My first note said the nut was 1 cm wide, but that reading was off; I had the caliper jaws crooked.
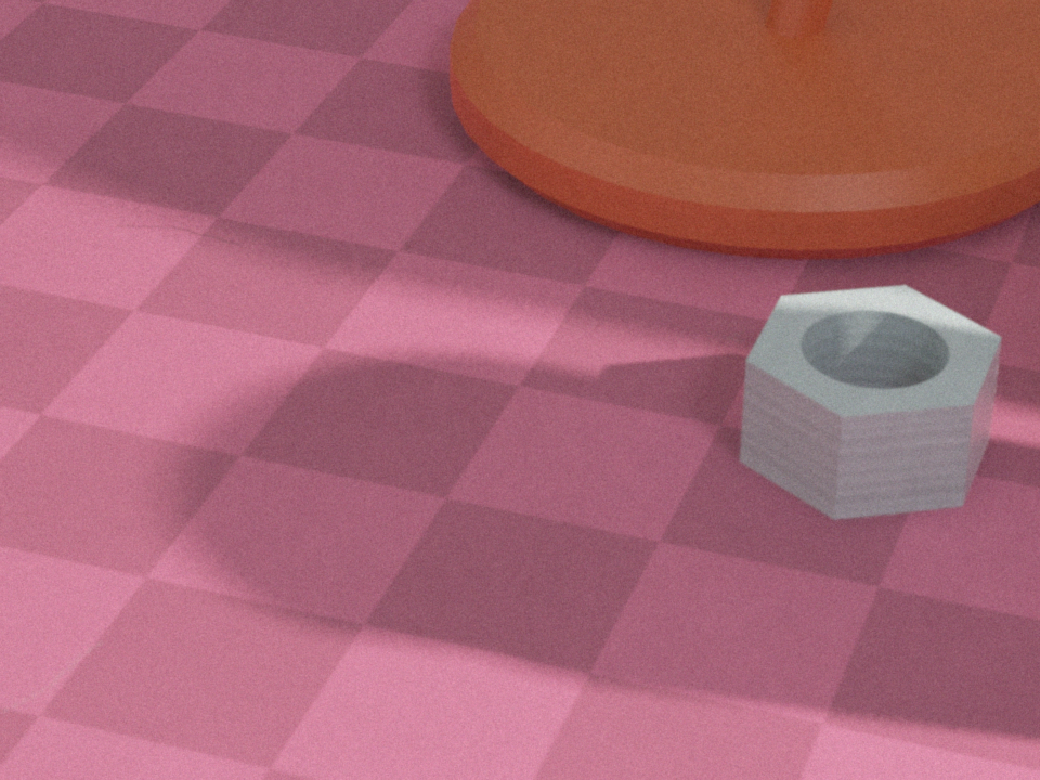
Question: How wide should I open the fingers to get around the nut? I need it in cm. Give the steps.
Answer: Depth ≈ 49.5 cm
Endpoints: (745, 394), (992, 410)
Apparent size = √((992 − 745)² + (410 − 394)²) = 248 px
Focal length ≈ 2980 px
Real size = depth × apparent size ÷ focal length = 49.5 × 248 ÷ 2980 = 4.1 cm
